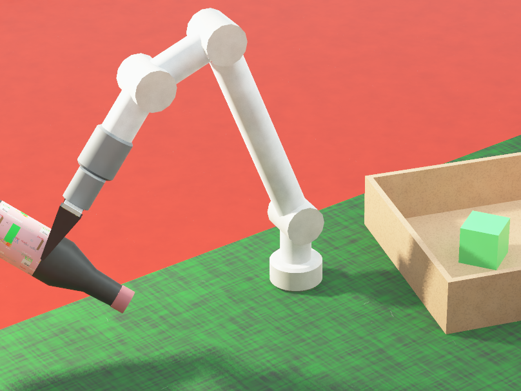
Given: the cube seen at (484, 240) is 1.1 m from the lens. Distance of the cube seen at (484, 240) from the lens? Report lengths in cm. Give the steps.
Distance from the camera = 110.0 cm (as stated)
No estimate is needed, so the answer is 110.0 cm.
